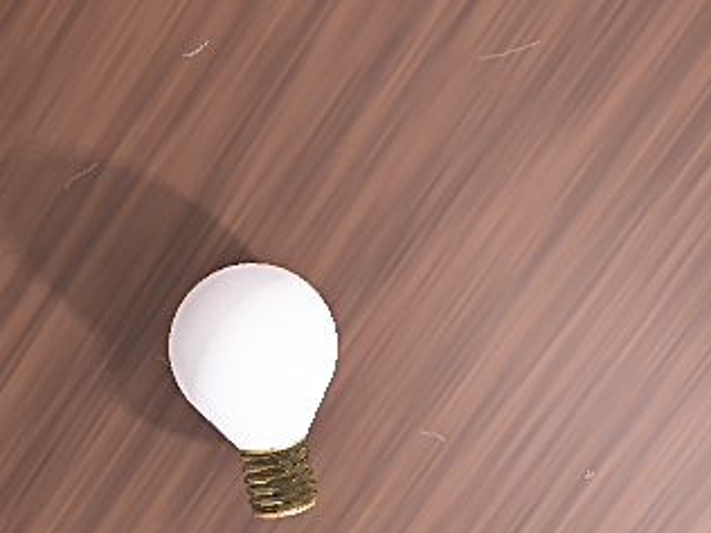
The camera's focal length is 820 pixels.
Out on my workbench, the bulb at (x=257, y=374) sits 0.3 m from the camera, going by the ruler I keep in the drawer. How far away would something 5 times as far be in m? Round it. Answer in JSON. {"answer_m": 1.5}
